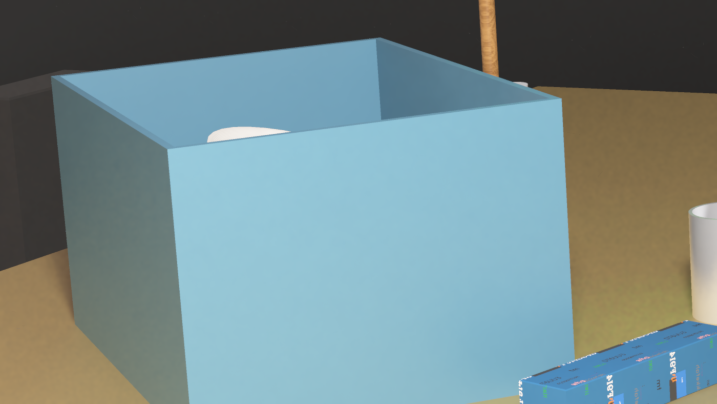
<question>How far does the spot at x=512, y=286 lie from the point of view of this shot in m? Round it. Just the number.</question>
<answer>1.7</answer>
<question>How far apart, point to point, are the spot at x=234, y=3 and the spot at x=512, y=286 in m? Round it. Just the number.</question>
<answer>4.3</answer>
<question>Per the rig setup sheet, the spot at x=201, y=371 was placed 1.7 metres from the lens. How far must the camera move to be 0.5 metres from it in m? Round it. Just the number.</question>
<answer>1.2</answer>
